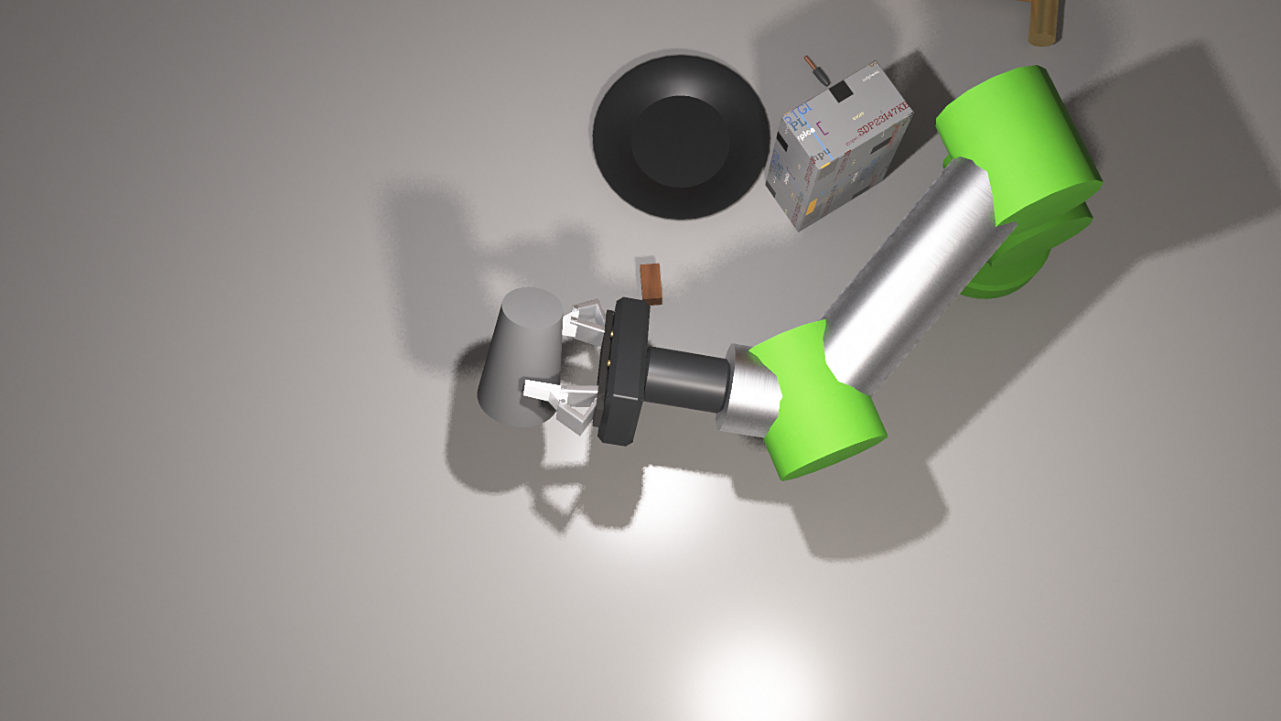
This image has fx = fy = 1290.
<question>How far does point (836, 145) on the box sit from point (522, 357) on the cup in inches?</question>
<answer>13.3 inches</answer>
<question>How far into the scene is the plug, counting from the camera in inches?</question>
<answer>51.2 inches</answer>
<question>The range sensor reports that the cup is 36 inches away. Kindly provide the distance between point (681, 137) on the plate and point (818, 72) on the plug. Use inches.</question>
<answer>5.5 inches</answer>
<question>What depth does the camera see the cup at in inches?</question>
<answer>36 inches</answer>
